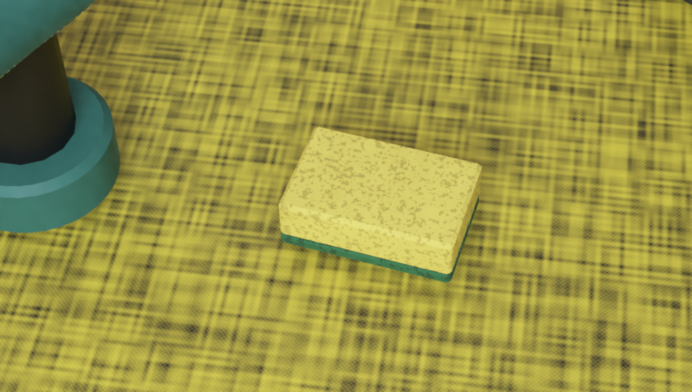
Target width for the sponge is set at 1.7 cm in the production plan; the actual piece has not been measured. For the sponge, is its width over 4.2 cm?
Yes
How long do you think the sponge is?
9.1 cm.
